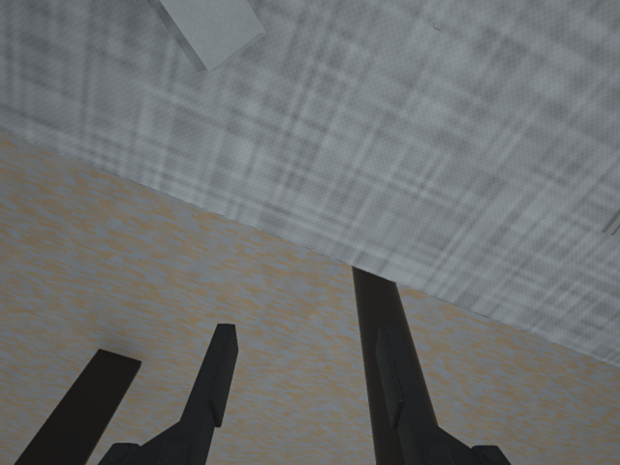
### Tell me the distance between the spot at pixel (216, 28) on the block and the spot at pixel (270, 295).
1197 mm

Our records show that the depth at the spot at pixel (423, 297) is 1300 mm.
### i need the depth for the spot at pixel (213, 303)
1353 mm

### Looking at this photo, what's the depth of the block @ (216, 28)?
119 mm

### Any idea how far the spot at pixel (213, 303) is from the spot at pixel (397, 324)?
927 mm

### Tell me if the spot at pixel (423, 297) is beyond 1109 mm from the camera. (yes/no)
yes

